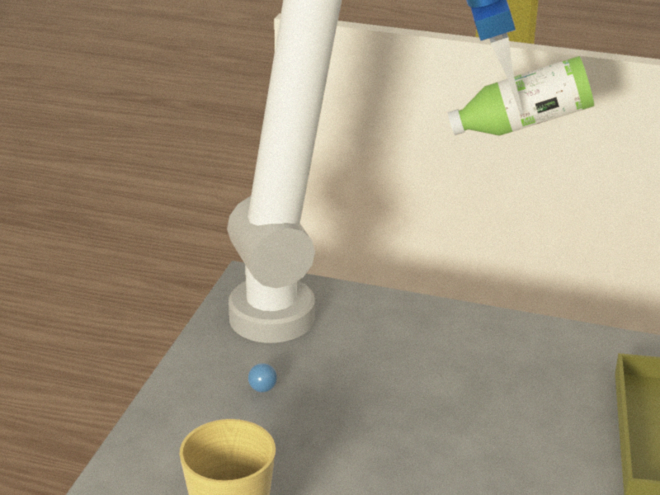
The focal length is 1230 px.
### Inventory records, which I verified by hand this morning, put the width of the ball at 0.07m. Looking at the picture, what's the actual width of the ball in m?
0.07m

